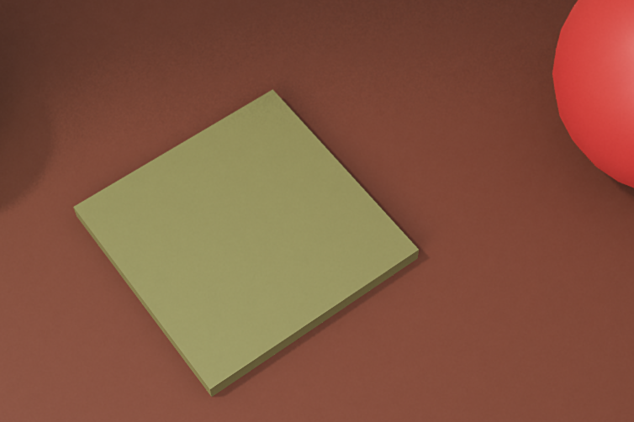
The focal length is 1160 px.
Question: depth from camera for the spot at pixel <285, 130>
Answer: Approx. 15 in

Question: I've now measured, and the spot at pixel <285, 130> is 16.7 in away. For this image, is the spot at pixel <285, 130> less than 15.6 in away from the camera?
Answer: No

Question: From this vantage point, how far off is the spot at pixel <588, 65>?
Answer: Approx. 14.7 in

